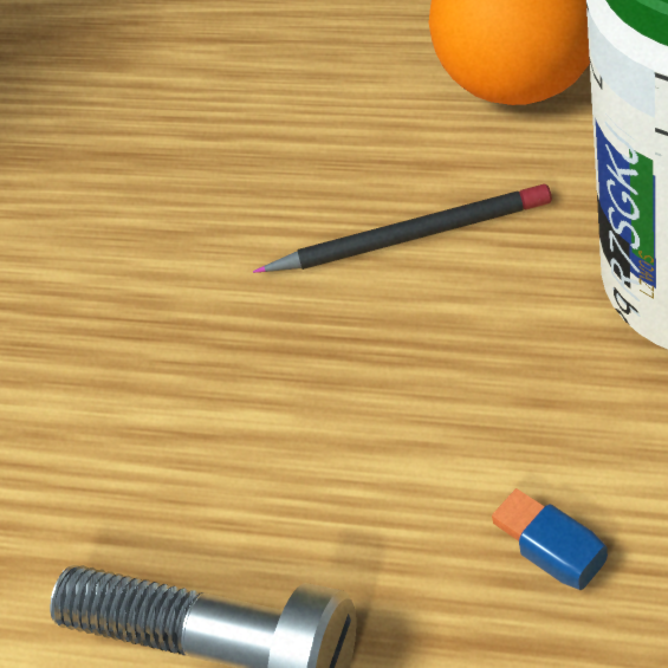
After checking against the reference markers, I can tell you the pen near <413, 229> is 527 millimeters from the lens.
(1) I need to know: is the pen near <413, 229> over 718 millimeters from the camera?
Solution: nope
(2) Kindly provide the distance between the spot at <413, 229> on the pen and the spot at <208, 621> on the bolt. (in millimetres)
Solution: 180 millimeters
